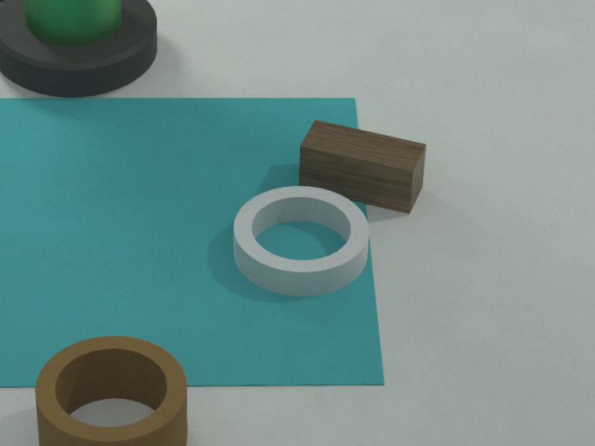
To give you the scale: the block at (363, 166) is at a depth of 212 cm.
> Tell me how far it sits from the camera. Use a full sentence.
Along the camera's viewing axis, the block at (363, 166) is 212 cm out.
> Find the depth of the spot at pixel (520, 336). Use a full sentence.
The spot at pixel (520, 336) has a depth from the camera of 200 cm.
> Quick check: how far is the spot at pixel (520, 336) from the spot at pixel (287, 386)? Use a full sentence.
Measured in 3D, the distance from the spot at pixel (520, 336) to the spot at pixel (287, 386) is 24 cm.
